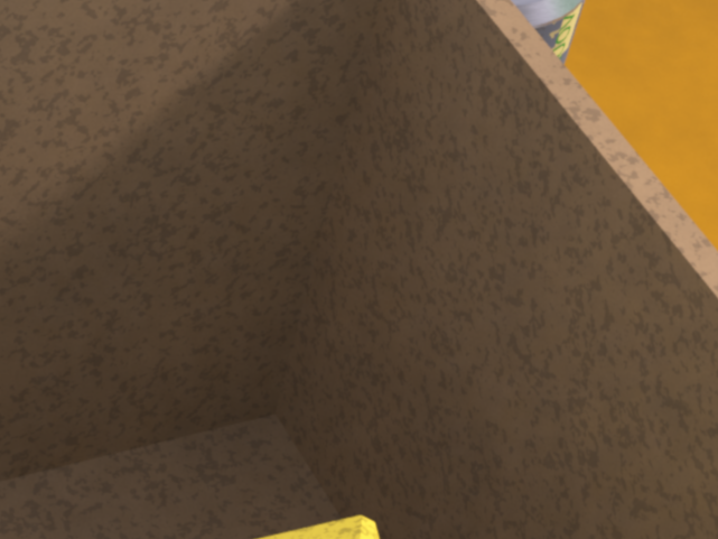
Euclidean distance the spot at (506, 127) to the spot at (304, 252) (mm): 104
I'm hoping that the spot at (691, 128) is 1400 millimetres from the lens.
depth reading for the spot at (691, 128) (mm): 2292
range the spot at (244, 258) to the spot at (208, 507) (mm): 69
